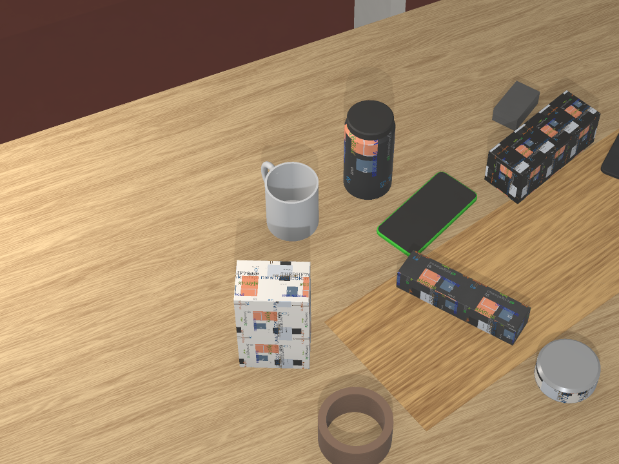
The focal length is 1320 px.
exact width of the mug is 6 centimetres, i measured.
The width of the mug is 6 centimetres.
